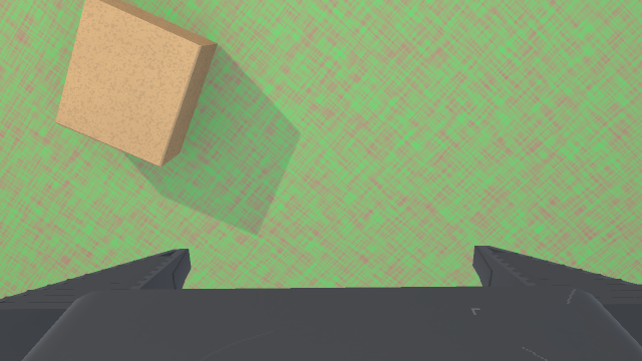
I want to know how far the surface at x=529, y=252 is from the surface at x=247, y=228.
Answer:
Around 16.6cm.
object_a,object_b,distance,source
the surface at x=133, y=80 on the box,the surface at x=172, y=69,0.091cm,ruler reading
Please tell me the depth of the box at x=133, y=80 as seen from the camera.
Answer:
Around 22.2cm.
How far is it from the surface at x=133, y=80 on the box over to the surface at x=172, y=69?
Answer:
That 0.091cm doesn't fit this picture. I'd estimate 2cm.
